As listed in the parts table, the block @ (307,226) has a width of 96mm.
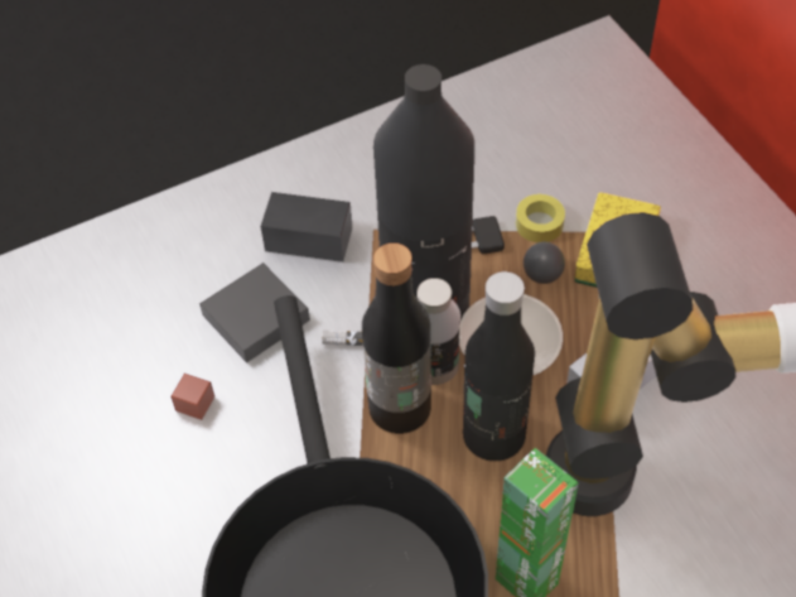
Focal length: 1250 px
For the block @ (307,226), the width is 96mm.
